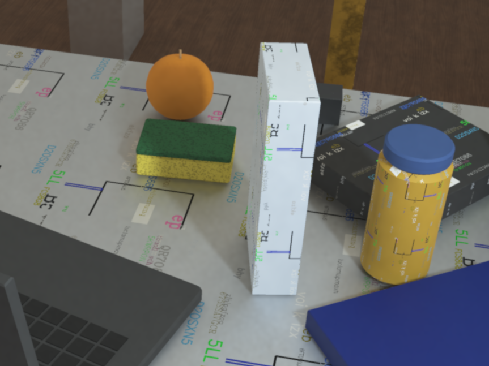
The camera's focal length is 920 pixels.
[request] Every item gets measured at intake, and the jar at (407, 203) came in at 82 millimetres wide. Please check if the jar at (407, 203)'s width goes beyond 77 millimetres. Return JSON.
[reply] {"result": true}
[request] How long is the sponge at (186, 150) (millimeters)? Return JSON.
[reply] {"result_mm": 132}
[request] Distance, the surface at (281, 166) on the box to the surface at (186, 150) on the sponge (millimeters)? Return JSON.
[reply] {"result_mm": 297}
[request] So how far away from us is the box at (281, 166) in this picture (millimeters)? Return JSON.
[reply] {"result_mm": 968}
